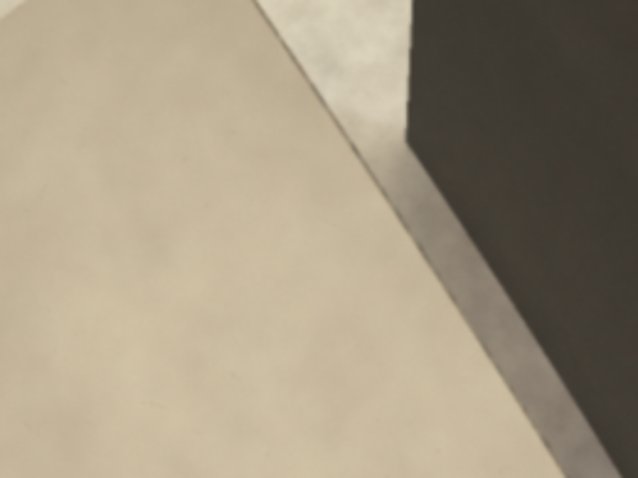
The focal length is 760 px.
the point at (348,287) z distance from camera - 29.9cm
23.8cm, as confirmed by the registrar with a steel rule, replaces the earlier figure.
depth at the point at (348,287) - 23.8cm
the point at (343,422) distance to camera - 23.2cm
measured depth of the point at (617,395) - 57.9cm
